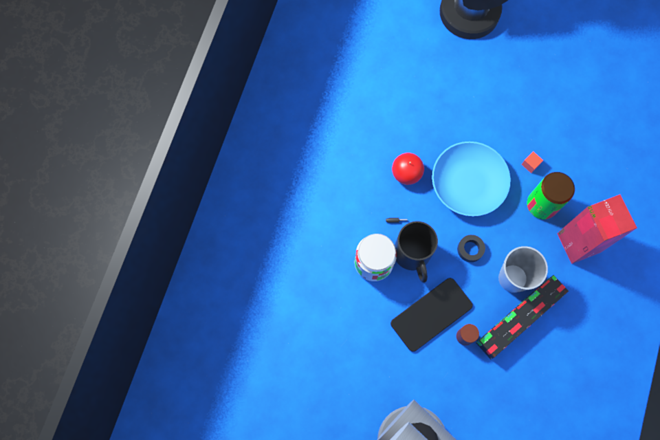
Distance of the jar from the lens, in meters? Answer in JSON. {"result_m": 1.56}
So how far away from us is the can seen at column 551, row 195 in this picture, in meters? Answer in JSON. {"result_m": 1.58}
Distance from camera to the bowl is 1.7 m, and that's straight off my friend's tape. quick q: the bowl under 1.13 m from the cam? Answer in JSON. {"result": false}
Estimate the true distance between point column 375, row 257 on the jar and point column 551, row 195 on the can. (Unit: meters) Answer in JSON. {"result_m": 0.36}
